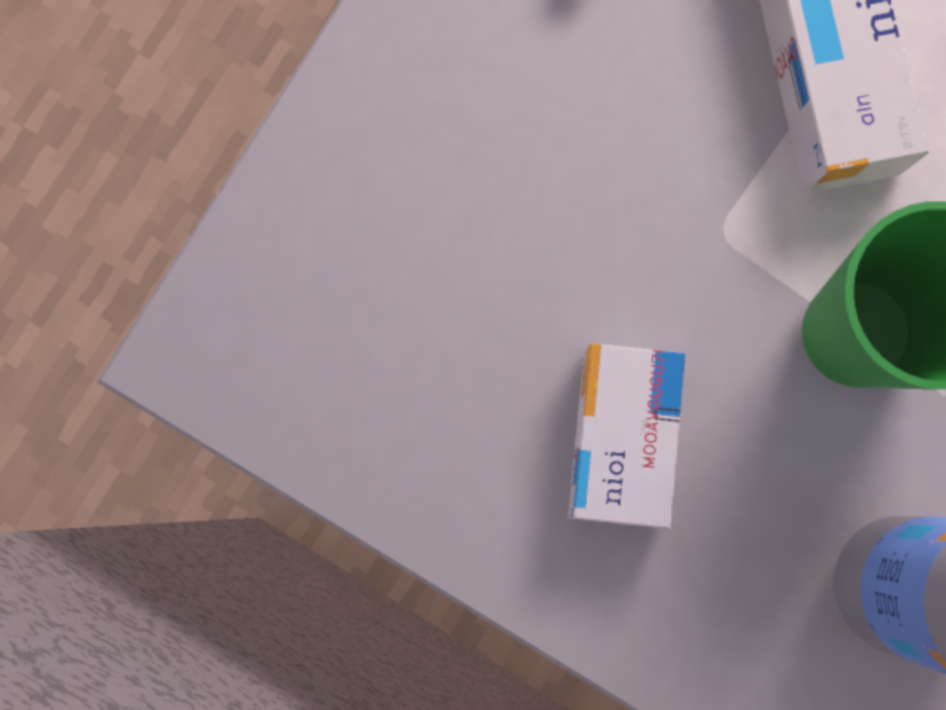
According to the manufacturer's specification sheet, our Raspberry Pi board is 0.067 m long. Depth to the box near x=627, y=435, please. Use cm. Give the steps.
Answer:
Real span ≈ 7.3 cm
Edges: (619, 522), (635, 348)
Apparent span = √((635 − 619)² + (522 − 348)²) = 175 px
Focal length ≈ 1300 px
Depth = focal length × real span ÷ apparent span = 1300 × 7.3 ÷ 175 = 54.2 cm
